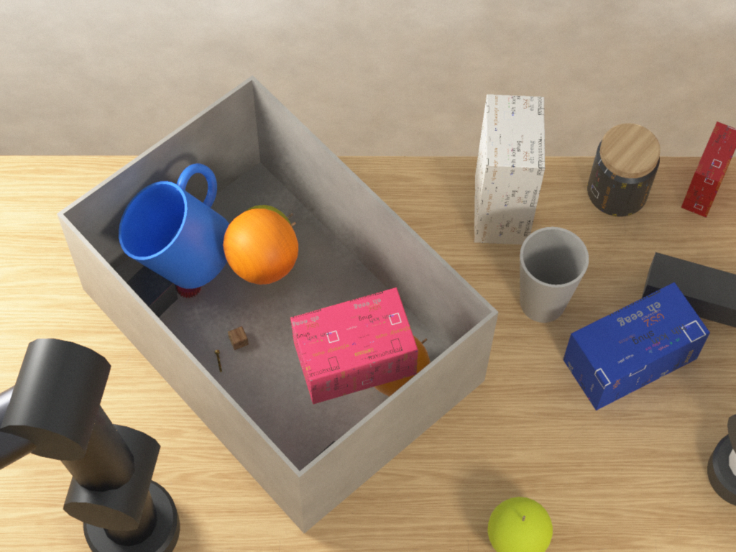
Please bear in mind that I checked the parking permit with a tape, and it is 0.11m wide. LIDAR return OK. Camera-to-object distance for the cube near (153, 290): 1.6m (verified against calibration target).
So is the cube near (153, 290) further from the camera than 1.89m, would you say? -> Nope
